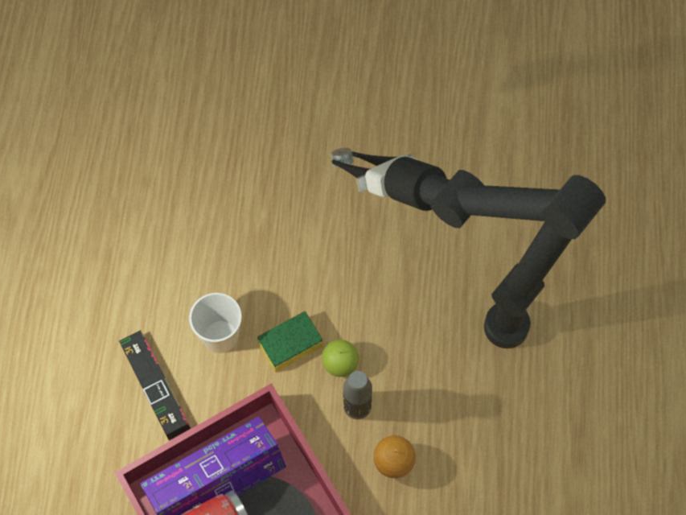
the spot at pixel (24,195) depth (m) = 2.47
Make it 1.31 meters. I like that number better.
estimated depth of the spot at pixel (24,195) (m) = 2.47
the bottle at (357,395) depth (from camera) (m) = 2.19
